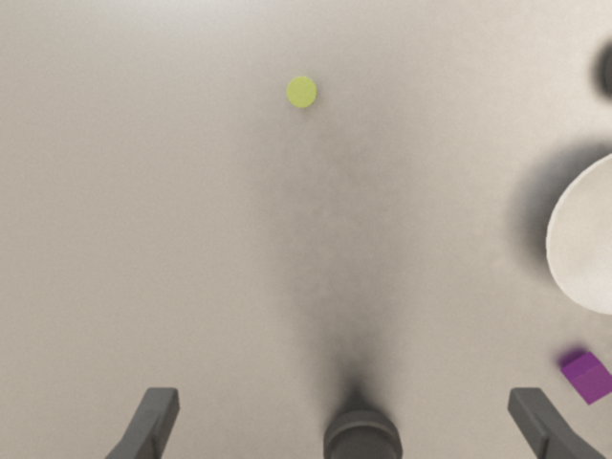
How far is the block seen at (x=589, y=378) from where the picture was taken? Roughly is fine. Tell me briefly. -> It's about 46 centimetres away.
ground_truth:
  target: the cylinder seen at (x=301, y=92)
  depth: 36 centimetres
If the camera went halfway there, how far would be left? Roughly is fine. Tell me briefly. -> Going by the figure you gave, it's 18 centimetres.
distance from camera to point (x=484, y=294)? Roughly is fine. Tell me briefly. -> Depth: 47 centimetres.
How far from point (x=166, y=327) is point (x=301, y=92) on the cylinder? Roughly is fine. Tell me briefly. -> Straight line: 29 centimetres.
